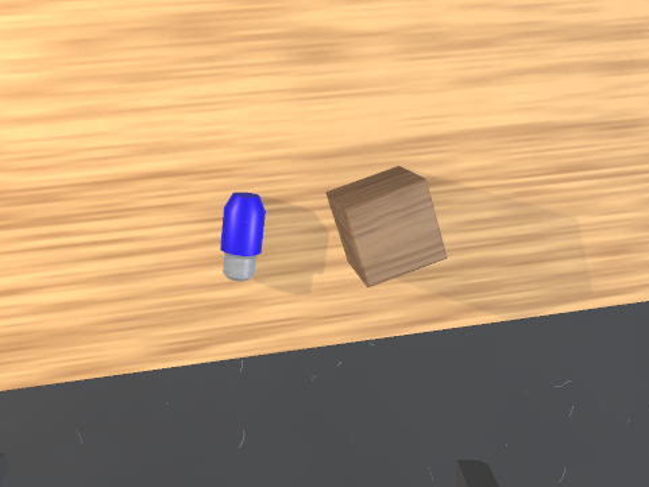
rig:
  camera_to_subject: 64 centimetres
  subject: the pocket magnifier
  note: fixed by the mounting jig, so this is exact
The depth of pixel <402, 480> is 35 centimetres.
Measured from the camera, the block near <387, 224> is 27 centimetres away.
